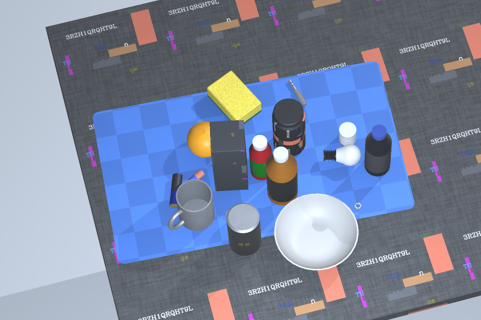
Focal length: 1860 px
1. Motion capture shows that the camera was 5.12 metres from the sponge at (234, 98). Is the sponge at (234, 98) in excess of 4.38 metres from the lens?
yes
